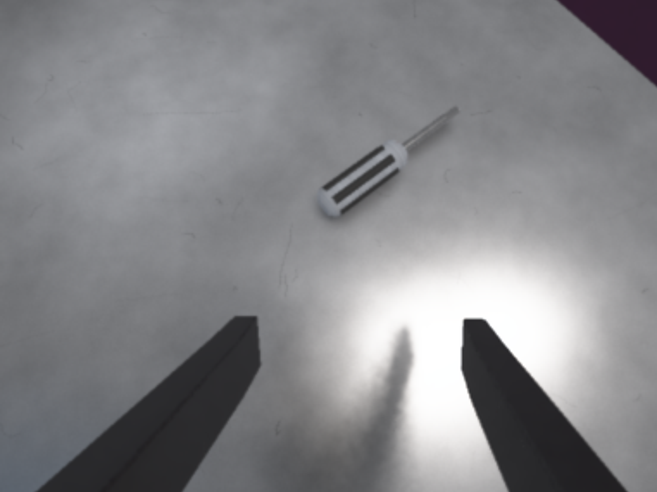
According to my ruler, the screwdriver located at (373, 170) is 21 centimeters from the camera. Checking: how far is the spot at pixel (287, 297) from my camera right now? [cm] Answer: 21.5 centimeters from the camera.
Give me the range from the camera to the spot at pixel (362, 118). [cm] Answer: The camera is 23.9 centimeters from the spot at pixel (362, 118).
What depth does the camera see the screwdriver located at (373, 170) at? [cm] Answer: 21 centimeters from the camera.
